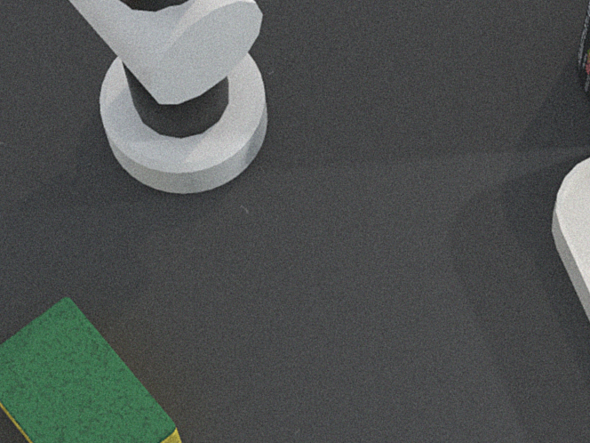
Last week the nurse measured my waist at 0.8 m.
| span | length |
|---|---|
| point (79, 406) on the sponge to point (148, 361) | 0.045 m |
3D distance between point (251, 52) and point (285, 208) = 0.075 m
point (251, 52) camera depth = 0.765 m
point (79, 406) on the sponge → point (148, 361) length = 0.045 m
